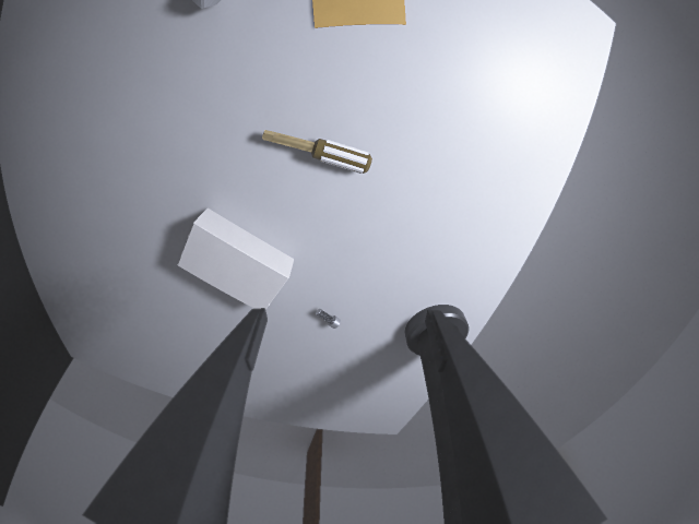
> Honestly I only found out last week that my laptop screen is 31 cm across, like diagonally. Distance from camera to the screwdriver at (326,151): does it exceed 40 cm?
Nope
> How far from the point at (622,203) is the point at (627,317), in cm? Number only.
119
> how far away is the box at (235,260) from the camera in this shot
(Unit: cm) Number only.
29
